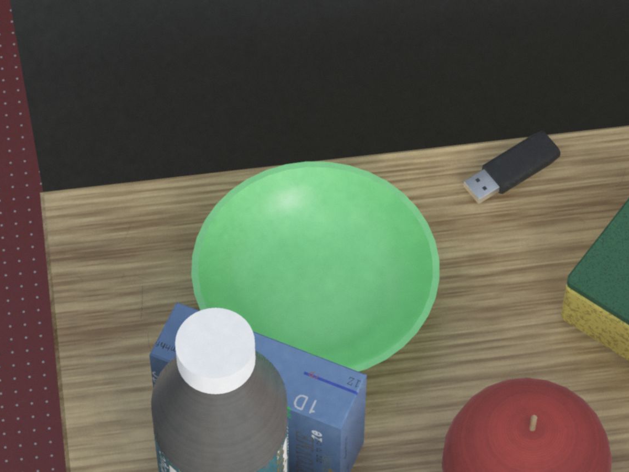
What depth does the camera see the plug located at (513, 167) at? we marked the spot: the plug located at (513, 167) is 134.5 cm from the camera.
134.5 cm
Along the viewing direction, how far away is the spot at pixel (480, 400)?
Roughly 121.9 cm
